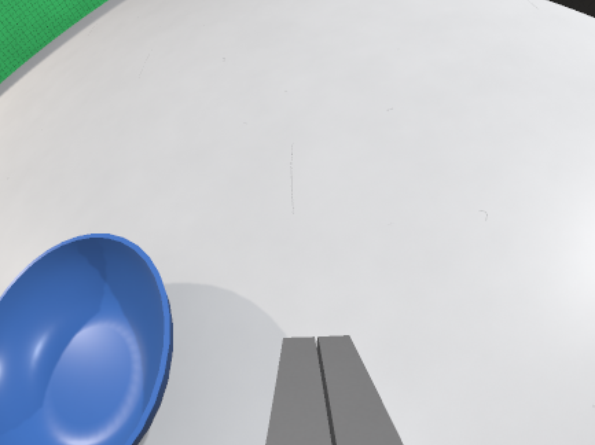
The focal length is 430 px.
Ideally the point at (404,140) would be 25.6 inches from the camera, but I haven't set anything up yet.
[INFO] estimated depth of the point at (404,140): 9.9 inches
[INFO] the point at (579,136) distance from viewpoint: 8.5 inches
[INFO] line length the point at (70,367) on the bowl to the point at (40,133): 12.6 inches
